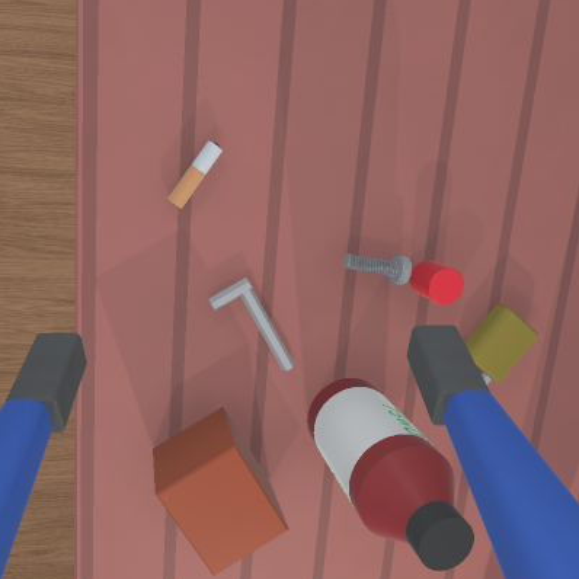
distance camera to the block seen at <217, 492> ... 32.4 centimeters
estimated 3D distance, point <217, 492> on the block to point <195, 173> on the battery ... 19.3 centimeters
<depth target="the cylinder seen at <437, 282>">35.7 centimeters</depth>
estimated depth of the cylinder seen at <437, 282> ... 35.7 centimeters
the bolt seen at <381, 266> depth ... 35.8 centimeters
